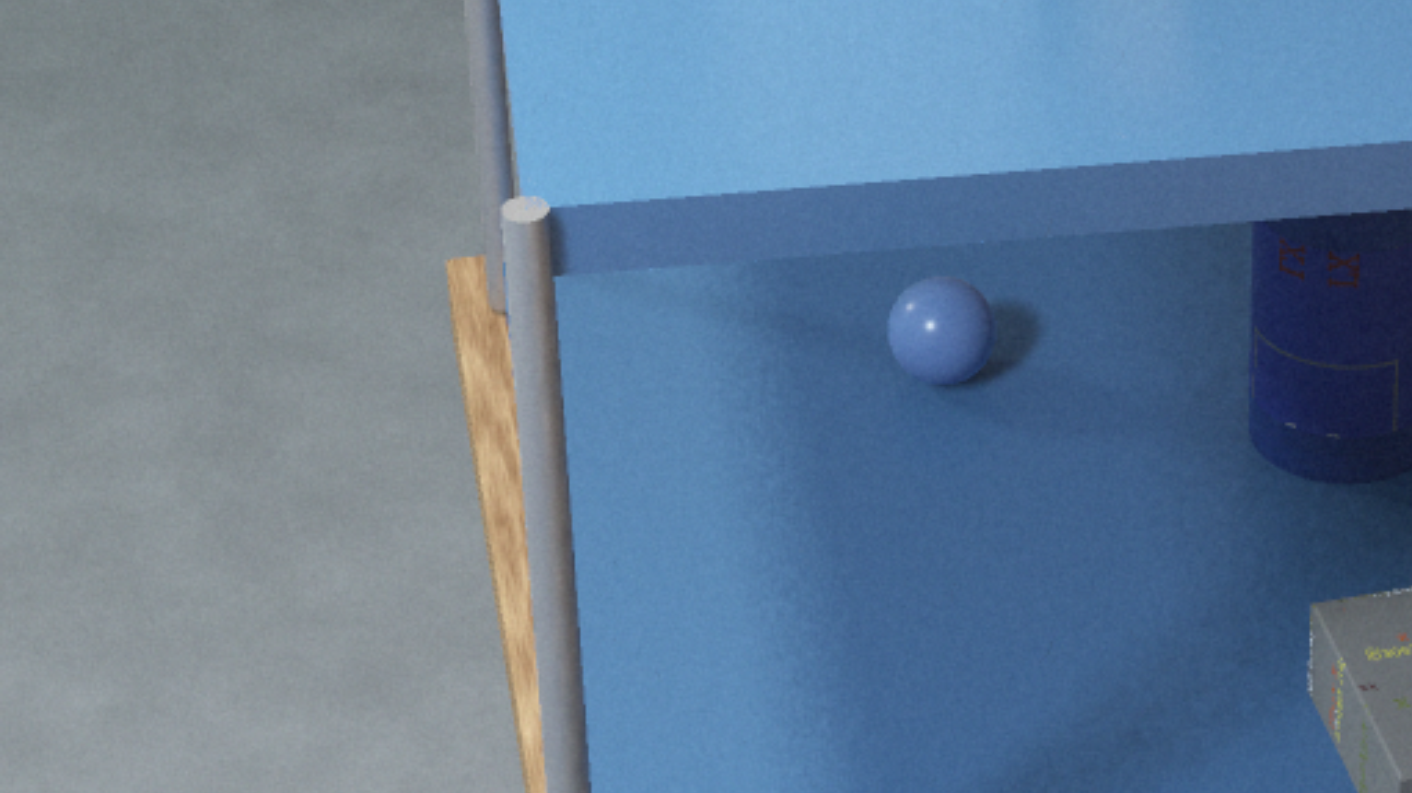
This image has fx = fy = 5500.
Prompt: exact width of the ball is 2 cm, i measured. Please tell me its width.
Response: 2 cm

